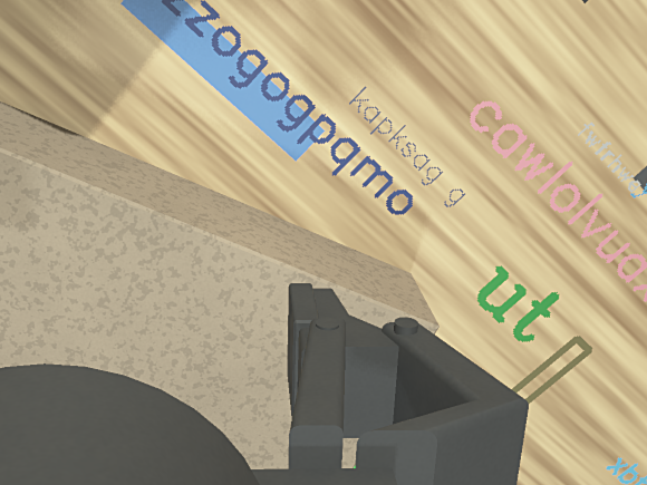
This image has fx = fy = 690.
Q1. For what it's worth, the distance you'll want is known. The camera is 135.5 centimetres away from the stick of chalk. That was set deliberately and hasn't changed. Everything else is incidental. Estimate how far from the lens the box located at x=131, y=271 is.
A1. 18.9 centimetres.

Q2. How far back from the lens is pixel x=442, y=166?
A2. 22.9 centimetres.

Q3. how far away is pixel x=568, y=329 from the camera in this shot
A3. 25.7 centimetres.

